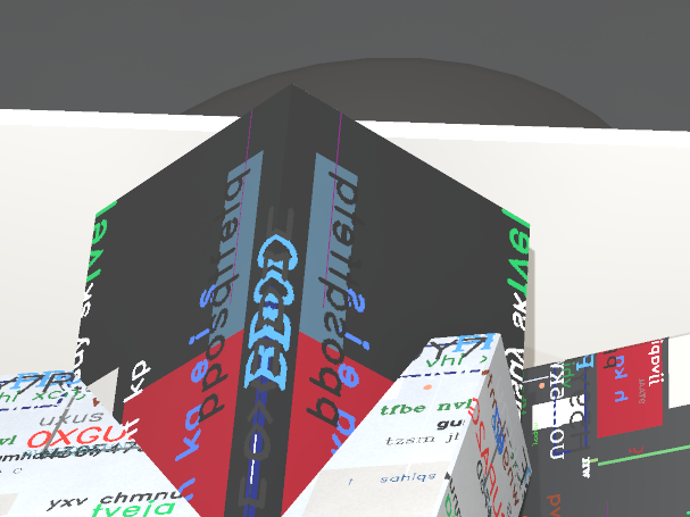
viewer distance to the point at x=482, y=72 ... 1.056 m.
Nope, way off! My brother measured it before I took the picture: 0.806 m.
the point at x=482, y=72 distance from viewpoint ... 0.806 m.
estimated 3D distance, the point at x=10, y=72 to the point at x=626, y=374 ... 0.312 m.
